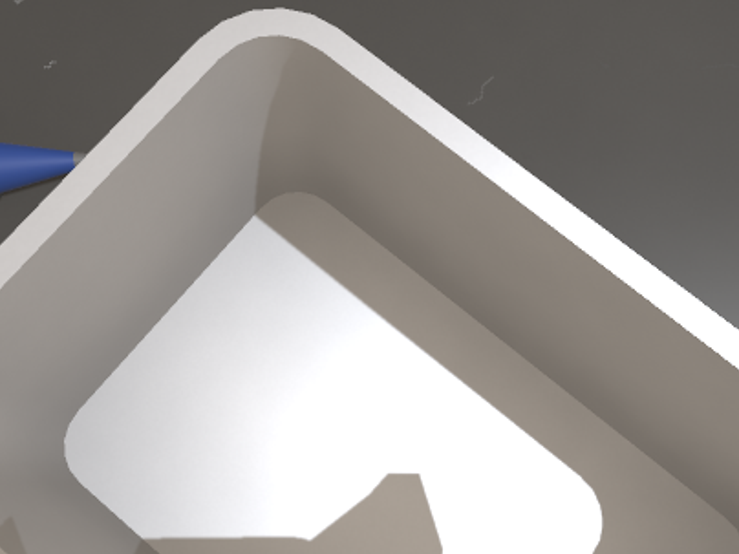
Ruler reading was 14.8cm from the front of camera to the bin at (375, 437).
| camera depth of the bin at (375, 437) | 14.8cm |
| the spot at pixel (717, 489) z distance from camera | 13.7cm |
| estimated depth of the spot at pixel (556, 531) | 14.5cm |
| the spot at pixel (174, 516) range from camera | 14.3cm |
